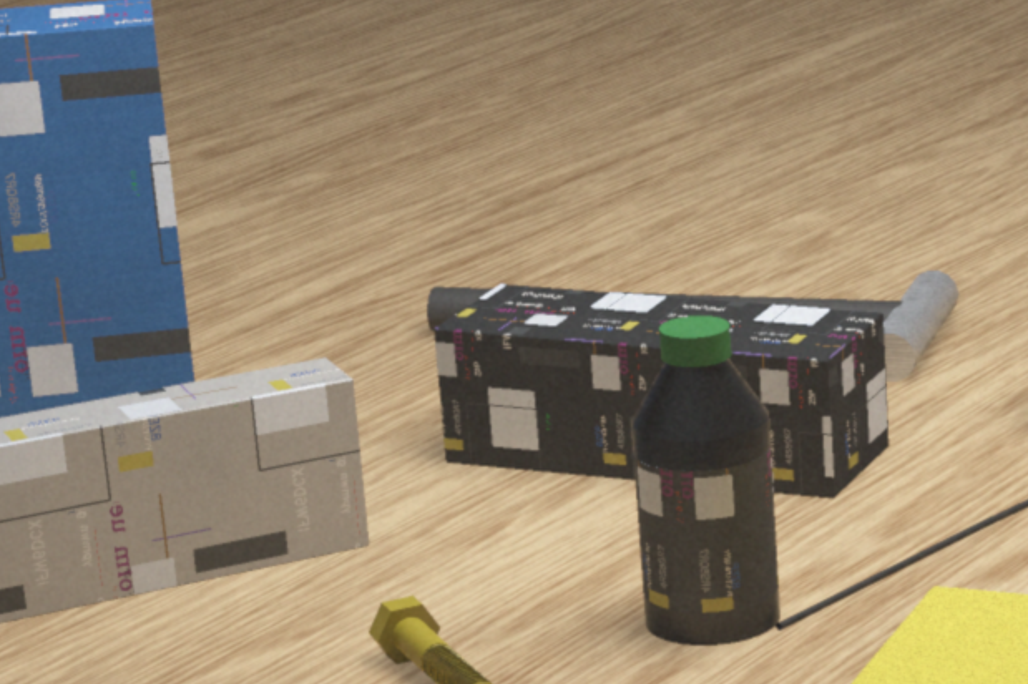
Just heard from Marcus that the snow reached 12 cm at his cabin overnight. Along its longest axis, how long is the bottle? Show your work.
Distance ≈ 160.2 cm
Opposite edges: (694, 316), (713, 644)
Apparent span = √((713 − 694)² + (644 − 316)²) = 329 px
Focal length ≈ 3730 px
Actual span = distance × apparent span ÷ focal length = 160.2 × 329 ÷ 3730 = 14.1 cm
